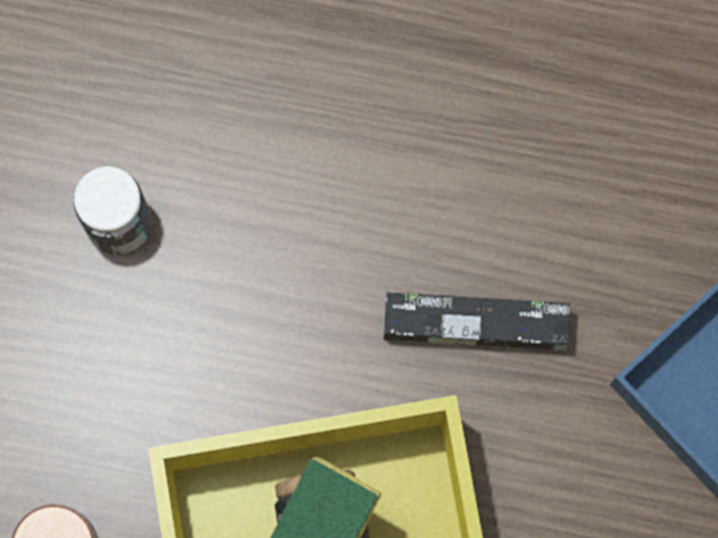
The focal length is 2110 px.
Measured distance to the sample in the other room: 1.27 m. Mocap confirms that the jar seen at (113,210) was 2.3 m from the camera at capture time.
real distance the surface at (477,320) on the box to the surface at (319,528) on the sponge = 0.31 m
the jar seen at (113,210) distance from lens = 2.3 m
